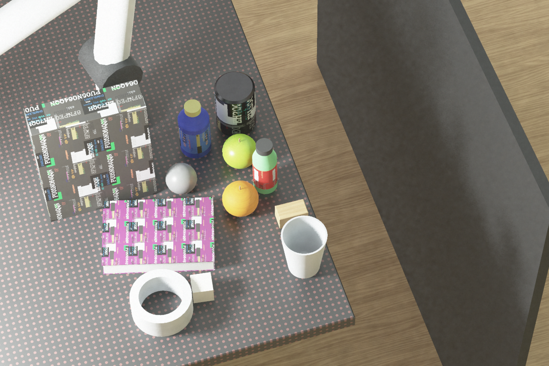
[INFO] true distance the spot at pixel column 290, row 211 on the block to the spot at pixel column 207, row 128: 0.7 ft
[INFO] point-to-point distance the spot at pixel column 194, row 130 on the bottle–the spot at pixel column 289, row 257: 1 ft
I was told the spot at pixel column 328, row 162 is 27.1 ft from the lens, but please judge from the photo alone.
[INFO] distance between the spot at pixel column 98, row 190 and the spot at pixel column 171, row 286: 0.7 ft
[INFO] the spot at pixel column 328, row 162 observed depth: 13.8 ft
